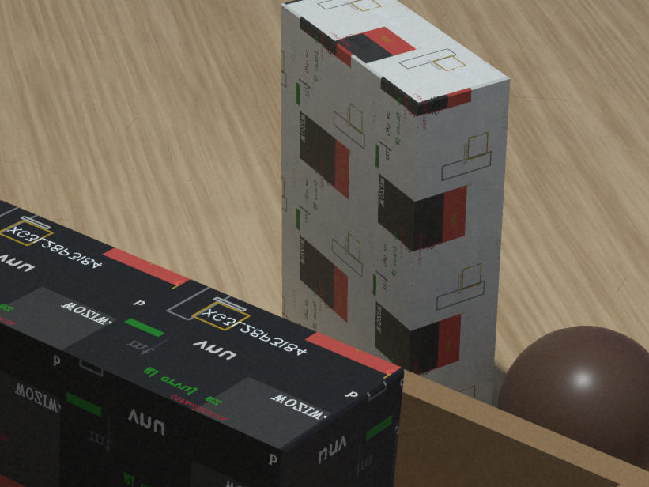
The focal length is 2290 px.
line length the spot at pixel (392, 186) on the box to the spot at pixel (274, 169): 25.8 cm
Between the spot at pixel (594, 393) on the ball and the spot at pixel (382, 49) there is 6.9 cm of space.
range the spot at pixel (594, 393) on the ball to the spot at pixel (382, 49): 6.9 cm
